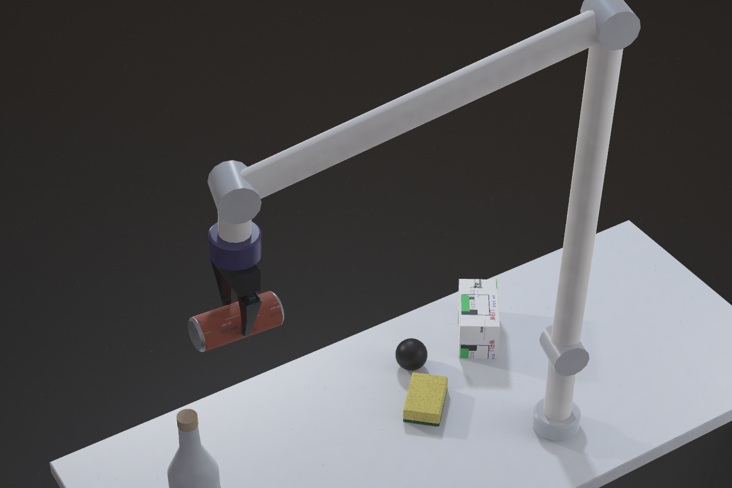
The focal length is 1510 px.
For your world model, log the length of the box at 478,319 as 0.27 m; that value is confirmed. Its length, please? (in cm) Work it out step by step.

True span = 27.0 cm (your figure)
Answer: 27.0 cm
